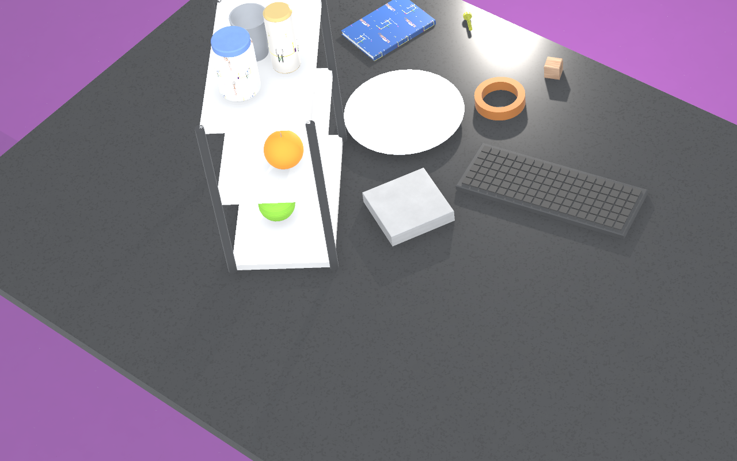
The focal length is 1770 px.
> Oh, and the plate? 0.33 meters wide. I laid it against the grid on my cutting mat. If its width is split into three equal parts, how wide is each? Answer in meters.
0.11 metres
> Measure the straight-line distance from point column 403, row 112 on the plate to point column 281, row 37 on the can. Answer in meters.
0.78 metres
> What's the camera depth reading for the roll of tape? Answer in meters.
4.84 metres
